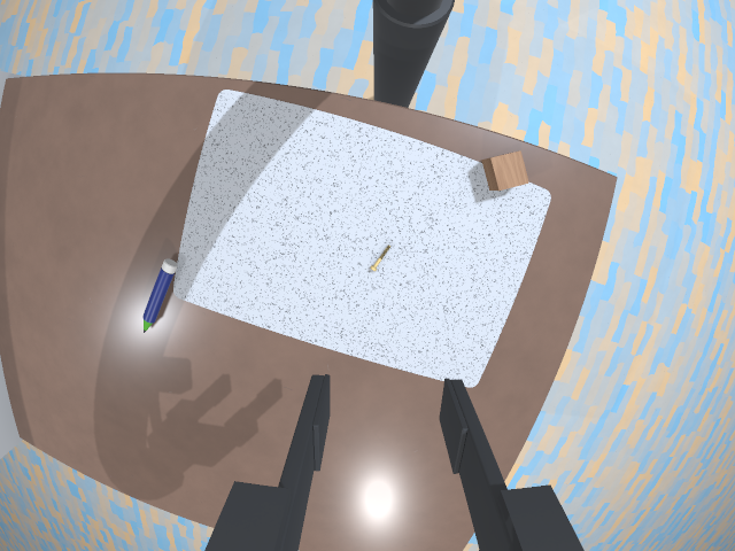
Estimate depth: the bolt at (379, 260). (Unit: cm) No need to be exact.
42
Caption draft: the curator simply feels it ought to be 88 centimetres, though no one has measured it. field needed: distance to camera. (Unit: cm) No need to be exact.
42
